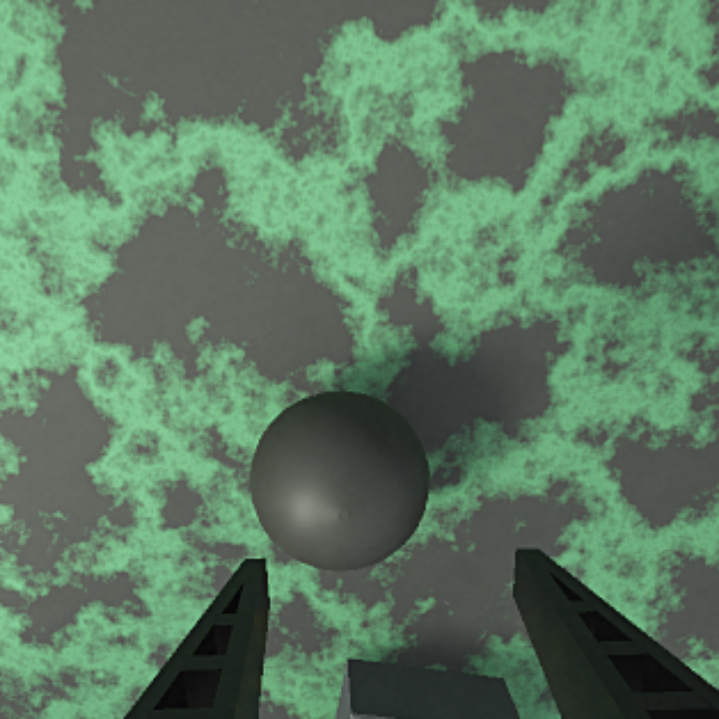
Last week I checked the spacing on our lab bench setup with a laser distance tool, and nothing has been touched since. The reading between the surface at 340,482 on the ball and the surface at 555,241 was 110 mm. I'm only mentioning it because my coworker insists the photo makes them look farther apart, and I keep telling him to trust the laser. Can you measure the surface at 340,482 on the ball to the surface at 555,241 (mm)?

110 mm

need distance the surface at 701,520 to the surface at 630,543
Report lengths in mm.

27 mm

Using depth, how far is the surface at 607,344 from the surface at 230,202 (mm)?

135 mm

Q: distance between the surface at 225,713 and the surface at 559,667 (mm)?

54 mm

